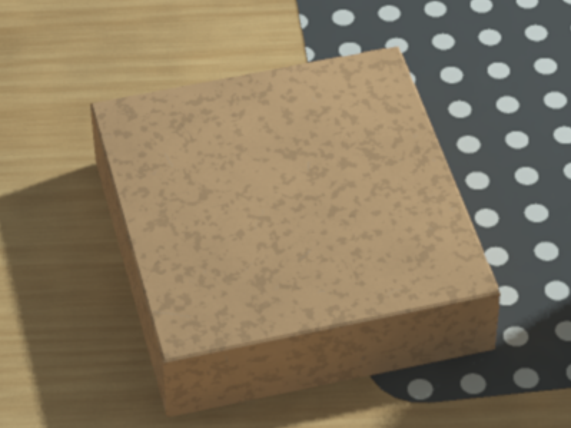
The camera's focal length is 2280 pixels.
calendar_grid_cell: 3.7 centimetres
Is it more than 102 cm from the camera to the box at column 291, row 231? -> Nope.
